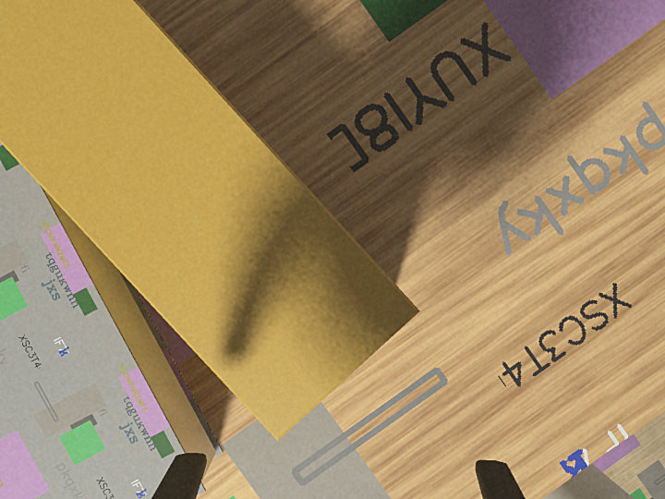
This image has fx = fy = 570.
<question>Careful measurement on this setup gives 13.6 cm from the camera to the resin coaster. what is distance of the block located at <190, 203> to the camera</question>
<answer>15.2 cm</answer>
